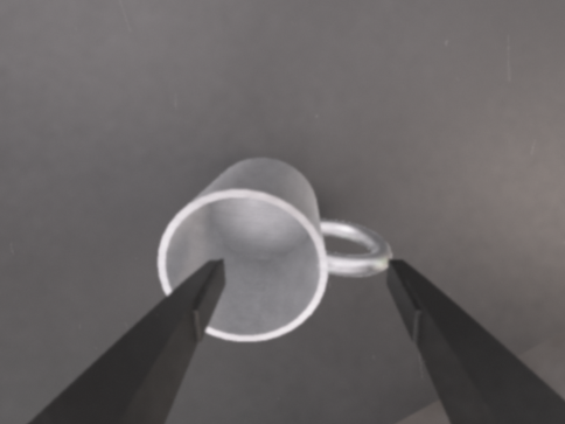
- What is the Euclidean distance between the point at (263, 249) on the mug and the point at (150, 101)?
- 4.6 inches
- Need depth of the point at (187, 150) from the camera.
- 7.6 inches
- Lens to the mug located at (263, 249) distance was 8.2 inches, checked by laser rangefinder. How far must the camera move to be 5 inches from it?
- 3.2 inches
